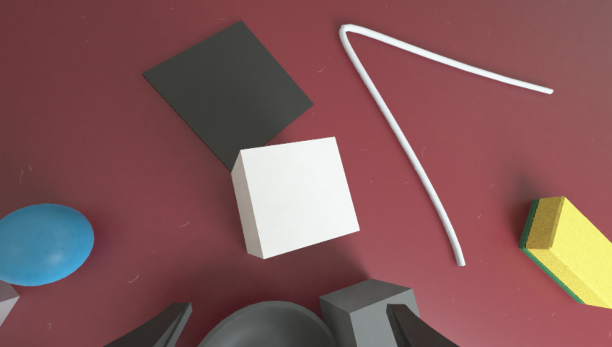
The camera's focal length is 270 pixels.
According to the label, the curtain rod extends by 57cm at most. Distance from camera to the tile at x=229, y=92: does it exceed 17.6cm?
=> Yep
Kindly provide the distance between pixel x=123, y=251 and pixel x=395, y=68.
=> About 27.5cm
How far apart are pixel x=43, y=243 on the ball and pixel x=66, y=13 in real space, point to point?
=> About 15.7cm
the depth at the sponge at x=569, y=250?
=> About 26cm
